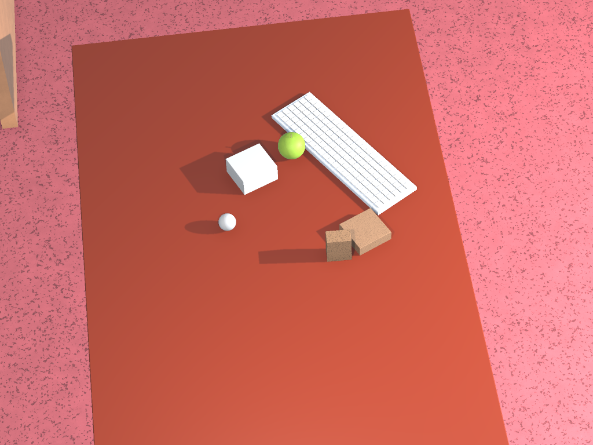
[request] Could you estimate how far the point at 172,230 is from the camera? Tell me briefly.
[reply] It's roughly 4.44 m from the lens.
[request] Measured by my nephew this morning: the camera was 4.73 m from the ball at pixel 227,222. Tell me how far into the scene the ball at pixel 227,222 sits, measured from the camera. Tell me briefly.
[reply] I'll go with the given 4.73 m.
